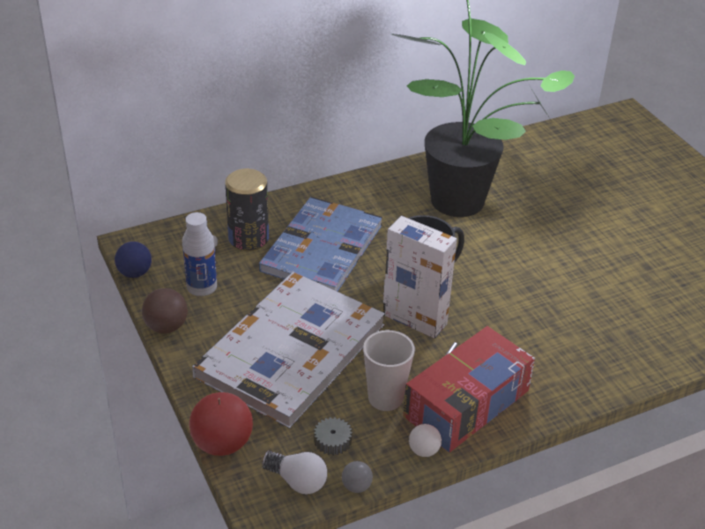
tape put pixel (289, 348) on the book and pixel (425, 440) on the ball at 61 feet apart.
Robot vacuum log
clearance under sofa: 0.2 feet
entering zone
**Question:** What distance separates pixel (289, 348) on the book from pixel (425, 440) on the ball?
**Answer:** That 61 feet doesn't fit this picture. I'd estimate 0.8 feet.

